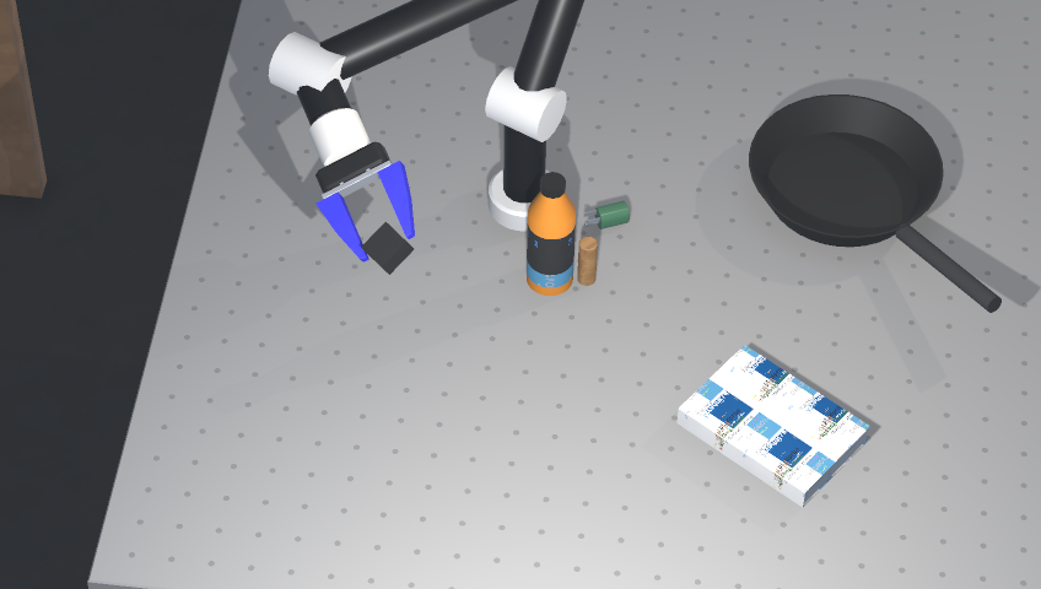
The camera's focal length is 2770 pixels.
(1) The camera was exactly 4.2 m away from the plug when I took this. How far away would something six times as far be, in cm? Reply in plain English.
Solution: It works out to 2520 cm.
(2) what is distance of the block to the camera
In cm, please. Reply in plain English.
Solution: 383 cm from the camera.
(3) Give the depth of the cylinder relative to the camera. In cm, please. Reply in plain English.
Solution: That's 410 cm.
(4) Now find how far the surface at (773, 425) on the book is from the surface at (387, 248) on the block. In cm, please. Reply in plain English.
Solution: 61 cm
